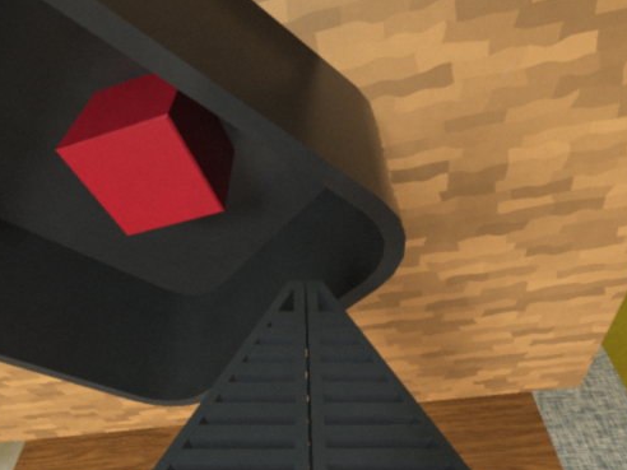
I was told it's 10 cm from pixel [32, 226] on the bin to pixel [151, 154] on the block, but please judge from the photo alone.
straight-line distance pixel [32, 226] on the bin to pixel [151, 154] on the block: 13.7 cm
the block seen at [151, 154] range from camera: 15.9 cm
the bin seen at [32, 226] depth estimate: 24.6 cm
